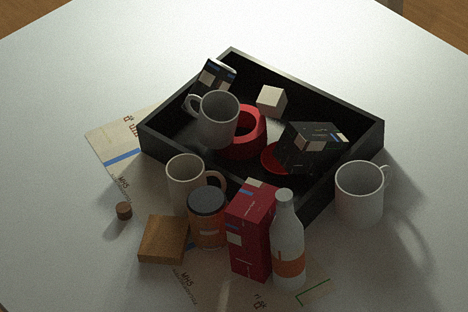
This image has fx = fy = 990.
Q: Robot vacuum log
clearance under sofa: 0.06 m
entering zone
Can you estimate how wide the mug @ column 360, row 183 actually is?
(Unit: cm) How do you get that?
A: Distance from the camera ≈ 184.3 cm
Edge pixels: (334, 189), (382, 199)
Apparent span = √((382 - 334)² + (199 - 189)²) = 49 px
Actual span = distance from the camera × apparent span / focal length = 184.3 × 49 / 990 = 9.1 cm
